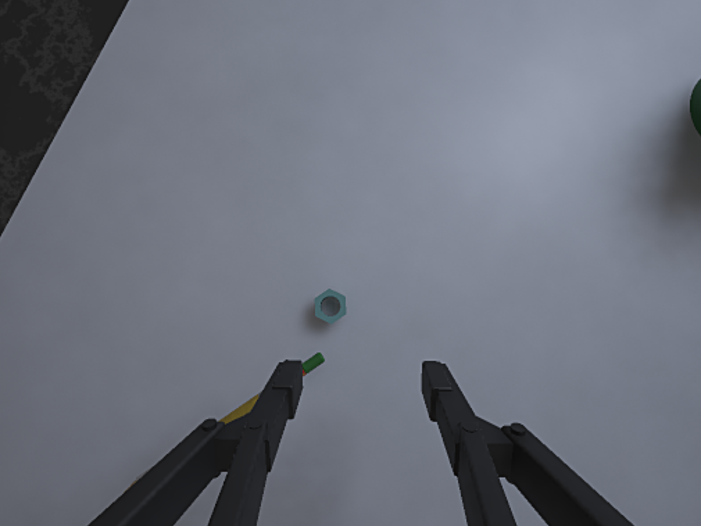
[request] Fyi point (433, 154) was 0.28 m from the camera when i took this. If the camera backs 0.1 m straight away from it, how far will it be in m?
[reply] 0.38 m
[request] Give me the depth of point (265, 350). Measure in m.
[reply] 0.256 m
